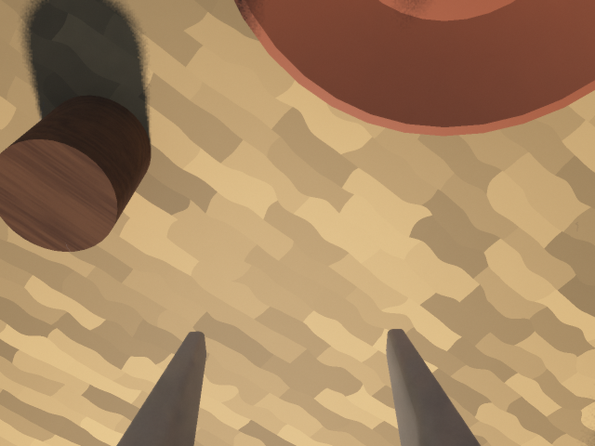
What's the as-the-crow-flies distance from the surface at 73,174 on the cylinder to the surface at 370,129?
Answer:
10.3 cm
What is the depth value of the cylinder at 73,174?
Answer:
17 cm
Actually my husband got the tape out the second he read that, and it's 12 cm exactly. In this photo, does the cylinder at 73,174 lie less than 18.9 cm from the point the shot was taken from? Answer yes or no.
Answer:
yes
